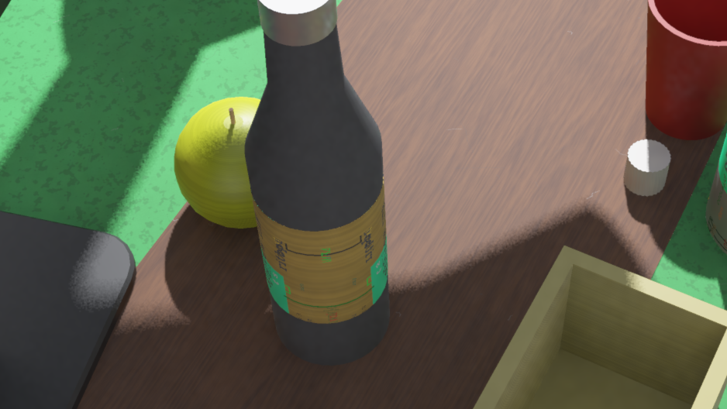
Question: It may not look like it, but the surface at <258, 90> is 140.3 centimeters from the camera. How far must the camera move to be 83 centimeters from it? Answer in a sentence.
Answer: Going by the figure you gave, it's 57.3 centimeters.

